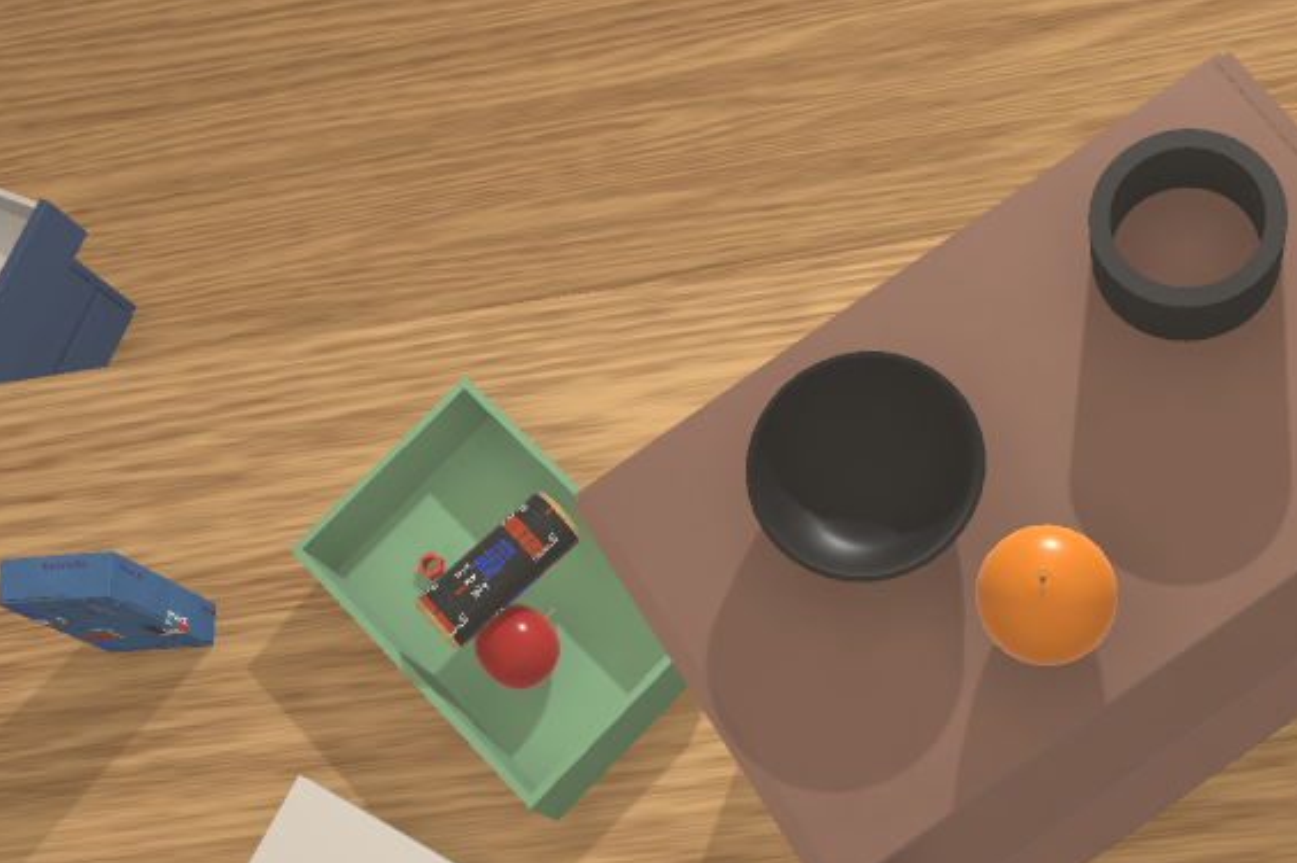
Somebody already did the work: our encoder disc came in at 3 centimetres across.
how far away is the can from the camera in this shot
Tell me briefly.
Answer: Maybe 153.1 centimetres.
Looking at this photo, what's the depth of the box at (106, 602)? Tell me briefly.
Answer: Somewhere near 152 centimetres.
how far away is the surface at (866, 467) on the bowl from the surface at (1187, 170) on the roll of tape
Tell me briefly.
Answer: That's roughly 22.5 centimetres.
